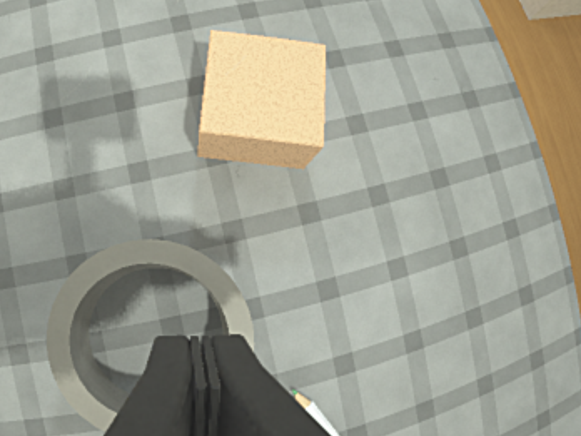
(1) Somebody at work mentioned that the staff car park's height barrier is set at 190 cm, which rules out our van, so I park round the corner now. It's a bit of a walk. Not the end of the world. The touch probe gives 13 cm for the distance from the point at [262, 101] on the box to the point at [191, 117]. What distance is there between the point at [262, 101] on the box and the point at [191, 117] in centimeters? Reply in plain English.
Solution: The stated value is 13 cm.
